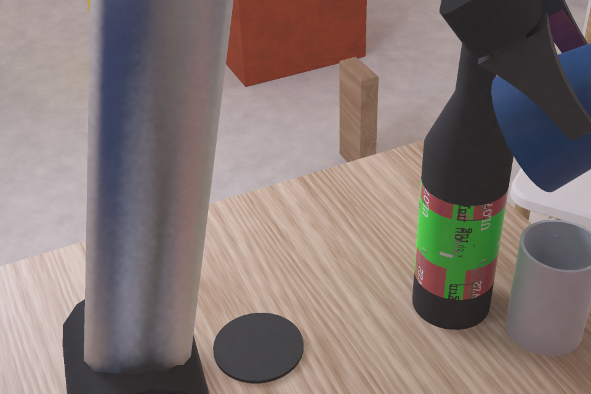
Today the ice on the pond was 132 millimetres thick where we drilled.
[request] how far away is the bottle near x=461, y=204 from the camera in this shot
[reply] 691 millimetres
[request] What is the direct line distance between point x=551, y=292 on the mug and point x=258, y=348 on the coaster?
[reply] 269 millimetres
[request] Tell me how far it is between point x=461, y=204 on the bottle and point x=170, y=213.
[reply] 346 millimetres
